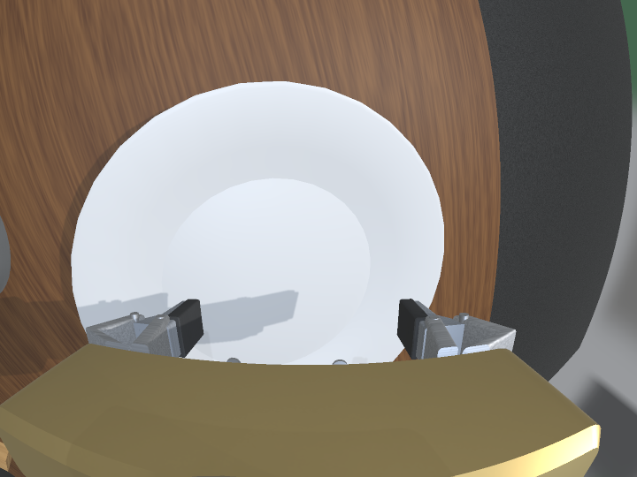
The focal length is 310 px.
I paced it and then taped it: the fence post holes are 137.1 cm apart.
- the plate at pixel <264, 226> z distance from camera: 18.3 cm
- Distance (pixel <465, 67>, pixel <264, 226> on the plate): 19.6 cm
